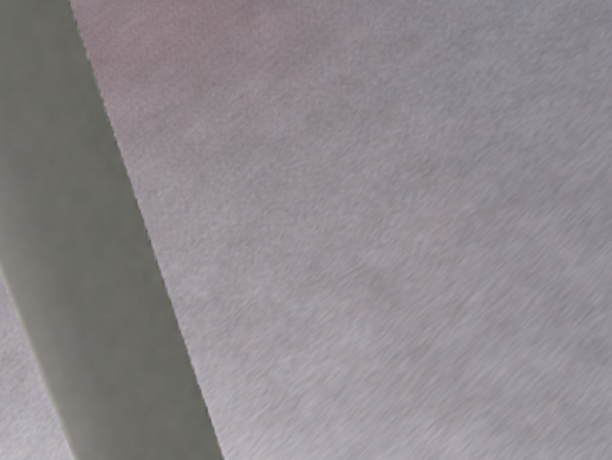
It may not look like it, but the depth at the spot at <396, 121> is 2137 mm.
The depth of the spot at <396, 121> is 2137 mm.
